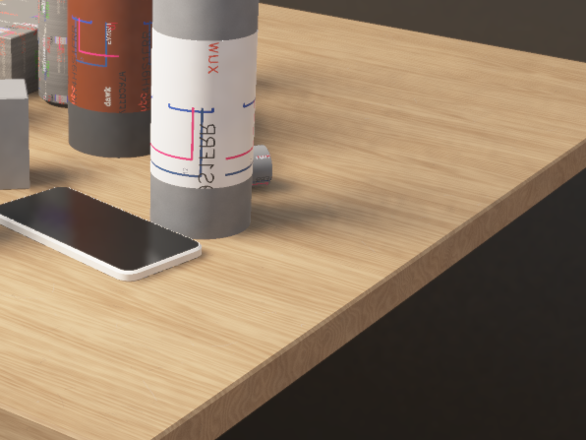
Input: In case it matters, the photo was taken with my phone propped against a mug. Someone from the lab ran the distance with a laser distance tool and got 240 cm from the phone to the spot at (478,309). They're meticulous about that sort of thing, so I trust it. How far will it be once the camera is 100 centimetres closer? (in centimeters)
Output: 140 centimetres
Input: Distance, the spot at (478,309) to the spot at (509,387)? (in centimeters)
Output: 13.5 centimetres
